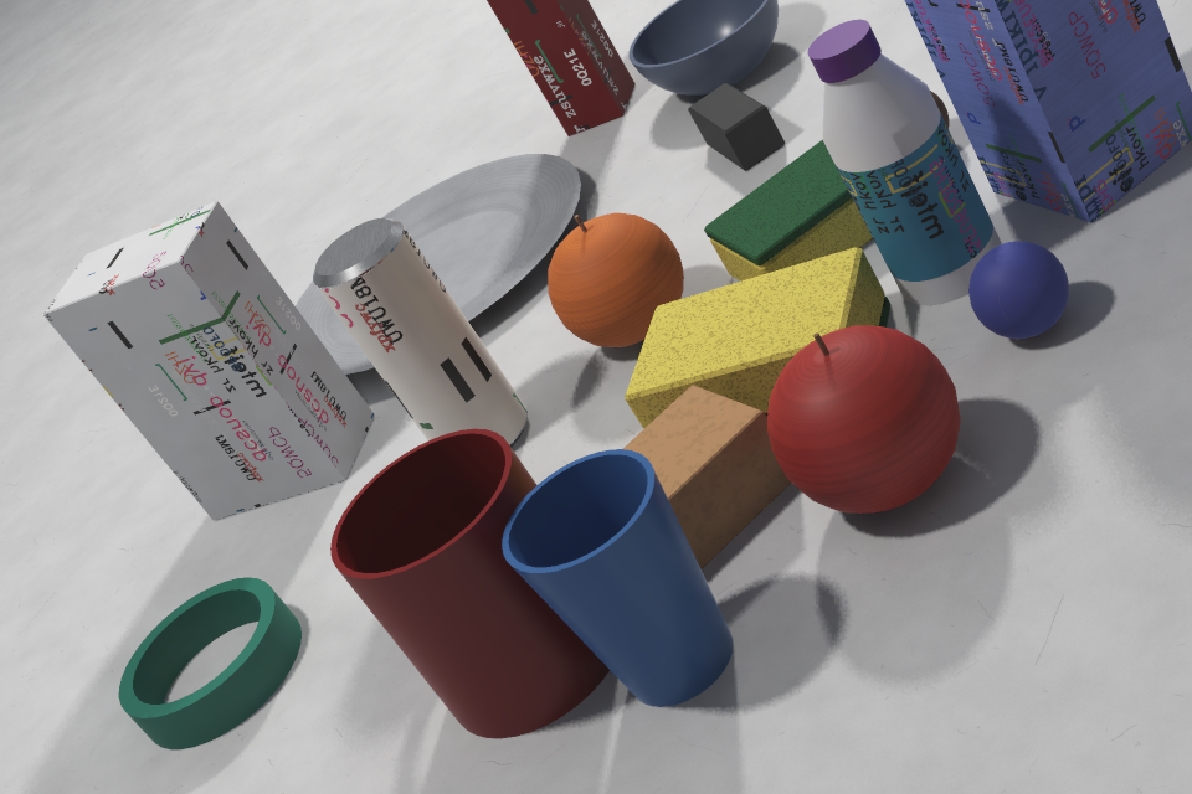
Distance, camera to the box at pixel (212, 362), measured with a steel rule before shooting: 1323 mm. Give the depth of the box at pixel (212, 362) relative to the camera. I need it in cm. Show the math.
Depth = 132.3 cm, as given
So the depth is 132.3 cm.
